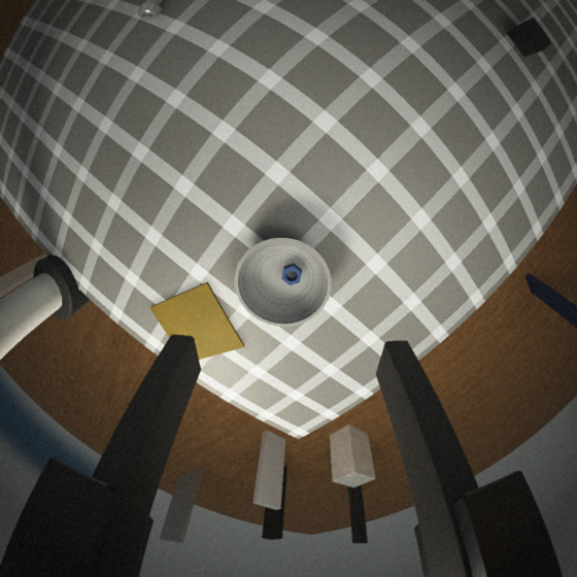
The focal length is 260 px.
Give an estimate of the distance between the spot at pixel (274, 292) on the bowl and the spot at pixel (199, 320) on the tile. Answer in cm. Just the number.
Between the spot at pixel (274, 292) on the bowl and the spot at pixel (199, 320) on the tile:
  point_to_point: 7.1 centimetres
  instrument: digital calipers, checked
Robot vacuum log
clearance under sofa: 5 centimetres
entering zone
7.1
